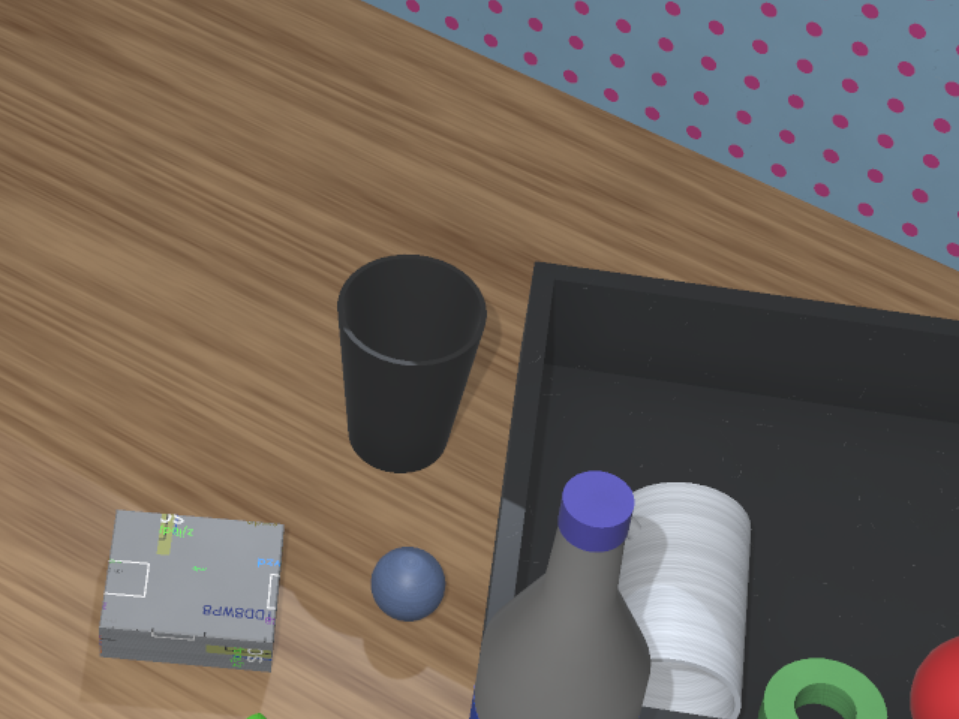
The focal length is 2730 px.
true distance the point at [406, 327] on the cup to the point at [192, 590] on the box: 20 centimeters
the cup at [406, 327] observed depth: 153 centimeters
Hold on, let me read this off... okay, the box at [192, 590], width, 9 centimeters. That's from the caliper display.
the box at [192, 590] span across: 9 centimeters
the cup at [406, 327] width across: 7 centimeters
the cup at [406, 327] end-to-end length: 12 centimeters
